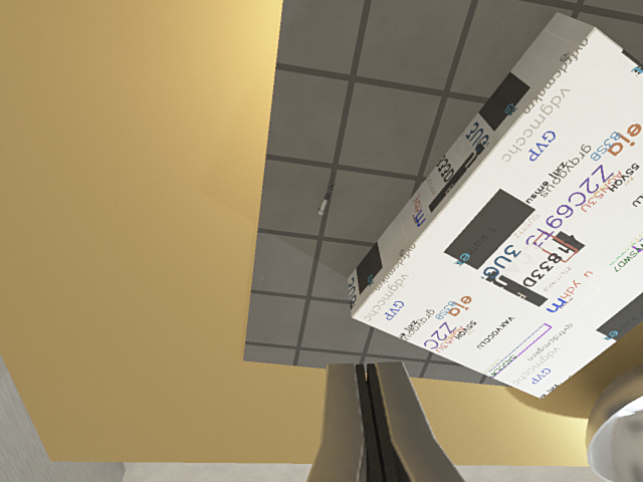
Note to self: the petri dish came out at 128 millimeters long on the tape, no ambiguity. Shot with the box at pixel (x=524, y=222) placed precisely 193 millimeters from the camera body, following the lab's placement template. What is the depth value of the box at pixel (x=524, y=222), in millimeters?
193 millimeters
